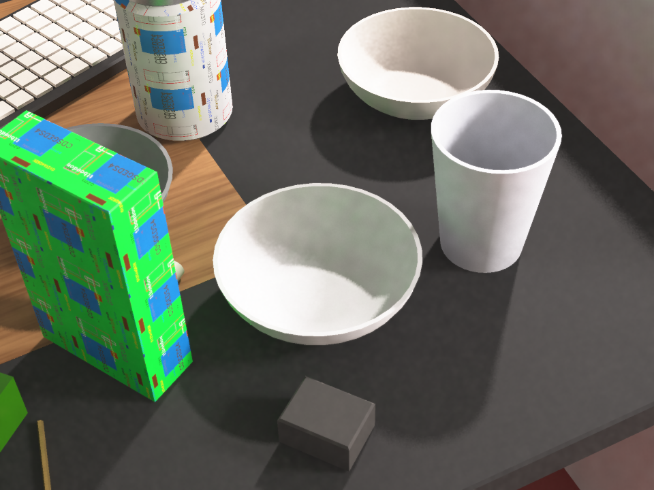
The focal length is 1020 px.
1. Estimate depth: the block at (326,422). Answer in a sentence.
I'd say 595 millimeters.
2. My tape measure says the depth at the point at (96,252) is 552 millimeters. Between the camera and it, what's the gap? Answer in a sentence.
That's 552 millimeters.
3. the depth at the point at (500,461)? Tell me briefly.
Depth: 604 millimeters.
